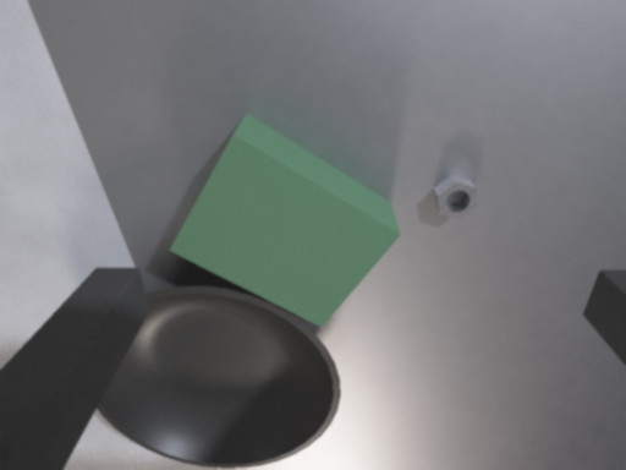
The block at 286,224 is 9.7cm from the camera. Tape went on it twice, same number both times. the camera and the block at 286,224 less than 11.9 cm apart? Yep
